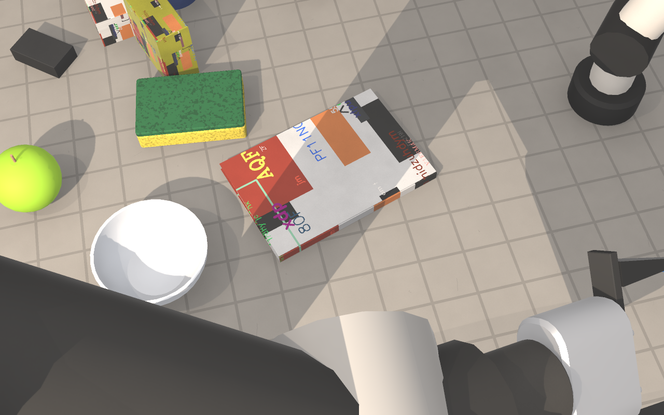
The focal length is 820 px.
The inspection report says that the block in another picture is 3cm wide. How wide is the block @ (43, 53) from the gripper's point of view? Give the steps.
Depth ≈ 88.5 cm
Edge pixels: (37, 68), (50, 36)
Apparent size = √((50 - 37)² + (68 - 36)²) = 35 px
Real size = depth · apparent size / focal length = 88.5 · 35 / 820 = 3.8 cm
